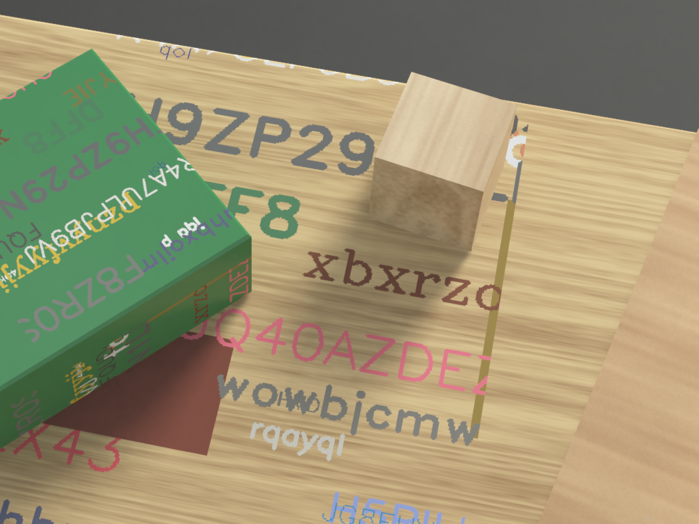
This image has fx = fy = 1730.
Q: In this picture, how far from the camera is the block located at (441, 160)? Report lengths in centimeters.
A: ~43.4 cm
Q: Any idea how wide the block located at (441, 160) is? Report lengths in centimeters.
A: ~3.2 cm
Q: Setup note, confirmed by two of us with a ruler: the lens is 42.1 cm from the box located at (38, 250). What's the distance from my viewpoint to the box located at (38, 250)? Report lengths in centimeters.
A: 42.1 cm
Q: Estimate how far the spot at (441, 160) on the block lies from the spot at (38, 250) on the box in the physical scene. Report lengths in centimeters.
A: ~10.2 cm
